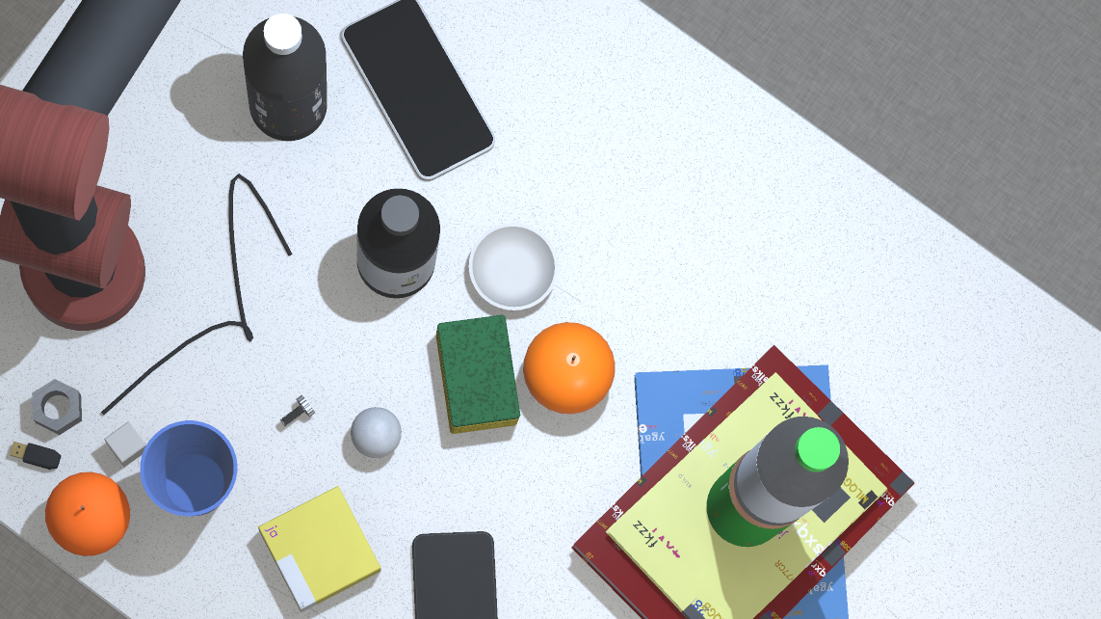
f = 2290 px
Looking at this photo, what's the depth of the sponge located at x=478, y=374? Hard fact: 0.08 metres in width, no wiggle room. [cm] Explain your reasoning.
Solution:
Real size ~ 8.0 cm (given)
Endpoints: (442, 379), (512, 369)
Apparent size = sqrt((512 - 442)**2 + (379 - 369)**2) = 71 px
Distance = focal length * real size / apparent size = 2290 * 8.0 / 71 = 258.0 cm
